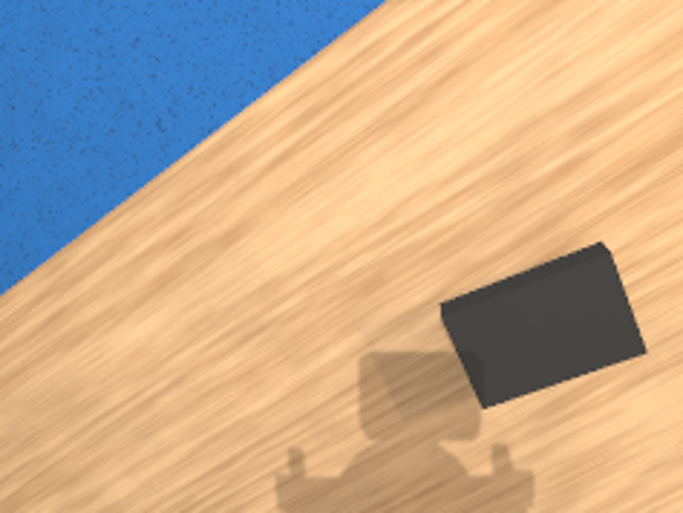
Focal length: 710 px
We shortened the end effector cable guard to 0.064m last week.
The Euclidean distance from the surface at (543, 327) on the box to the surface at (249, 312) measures 0.178m.
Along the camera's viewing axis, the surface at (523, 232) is 0.41m out.
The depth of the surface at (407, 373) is 0.446m.
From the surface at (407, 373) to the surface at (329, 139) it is 0.153m.
